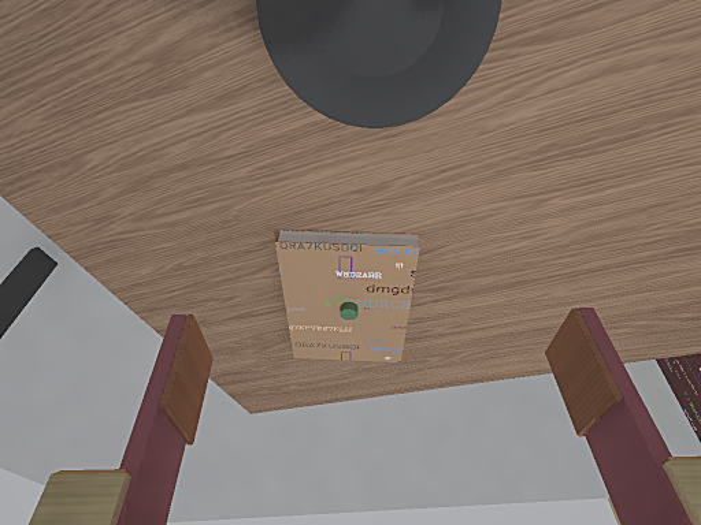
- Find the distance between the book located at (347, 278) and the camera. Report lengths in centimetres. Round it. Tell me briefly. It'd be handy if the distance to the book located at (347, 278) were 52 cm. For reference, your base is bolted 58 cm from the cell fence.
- The book located at (347, 278) sits about 46 cm away.
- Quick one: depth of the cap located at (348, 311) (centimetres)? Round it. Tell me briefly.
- Maybe 49 cm.
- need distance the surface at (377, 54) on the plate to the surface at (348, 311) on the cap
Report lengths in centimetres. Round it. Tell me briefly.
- Roughly 27 cm in a straight line.
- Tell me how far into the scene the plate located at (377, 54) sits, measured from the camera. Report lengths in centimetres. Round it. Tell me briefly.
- Estimated at 31 cm.
